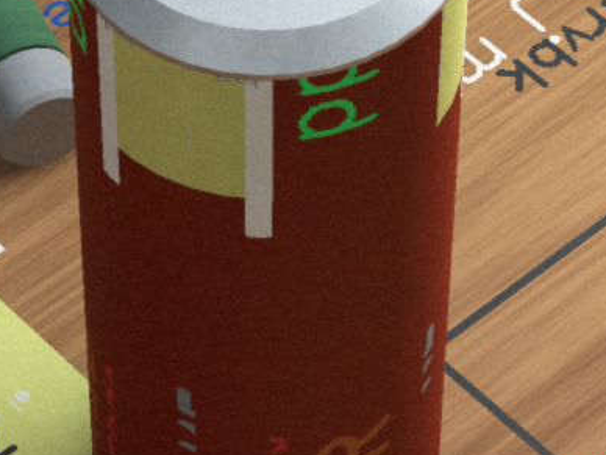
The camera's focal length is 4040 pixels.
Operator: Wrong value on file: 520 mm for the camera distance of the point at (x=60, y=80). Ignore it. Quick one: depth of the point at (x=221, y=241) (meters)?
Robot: Roughly 0.537 m
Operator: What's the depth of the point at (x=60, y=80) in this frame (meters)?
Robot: Roughly 0.658 m
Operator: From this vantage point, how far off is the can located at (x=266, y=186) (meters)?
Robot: Roughly 0.527 m
